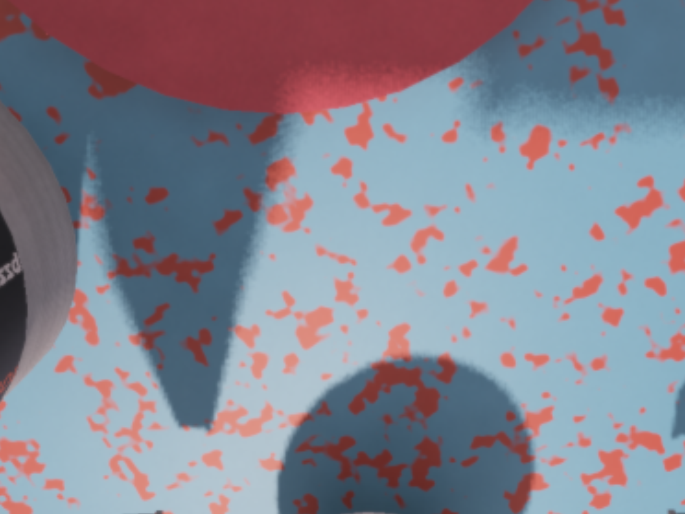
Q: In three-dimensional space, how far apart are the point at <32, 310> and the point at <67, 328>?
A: 1.7 centimetres
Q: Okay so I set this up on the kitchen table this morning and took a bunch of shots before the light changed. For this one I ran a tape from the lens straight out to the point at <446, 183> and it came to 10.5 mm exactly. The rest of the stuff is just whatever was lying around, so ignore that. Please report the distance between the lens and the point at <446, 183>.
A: 10.5 mm can't be right. It looks like about 10.5 centimetres.
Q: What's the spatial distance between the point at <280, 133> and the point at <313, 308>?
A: 2.6 centimetres
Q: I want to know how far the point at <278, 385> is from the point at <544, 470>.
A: 4.5 centimetres
